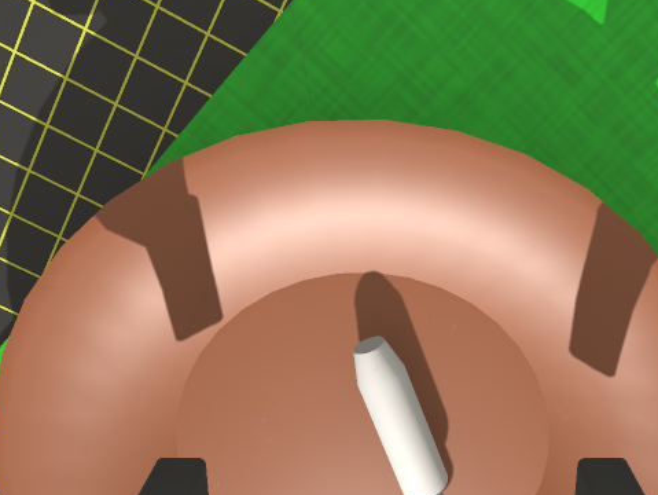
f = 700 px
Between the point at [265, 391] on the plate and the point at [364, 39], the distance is 7.3 centimeters.
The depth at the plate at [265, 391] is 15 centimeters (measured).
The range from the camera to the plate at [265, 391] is 15 centimeters.
